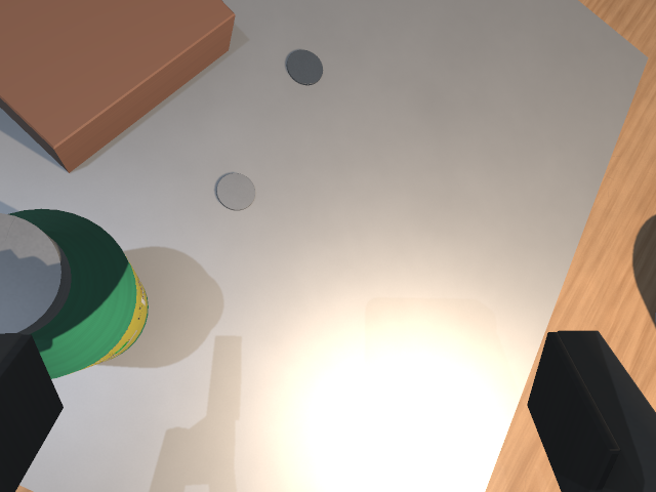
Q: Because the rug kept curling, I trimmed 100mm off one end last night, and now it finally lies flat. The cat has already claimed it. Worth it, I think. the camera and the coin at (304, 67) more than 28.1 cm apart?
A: Yes
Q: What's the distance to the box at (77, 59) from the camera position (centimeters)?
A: 25.4
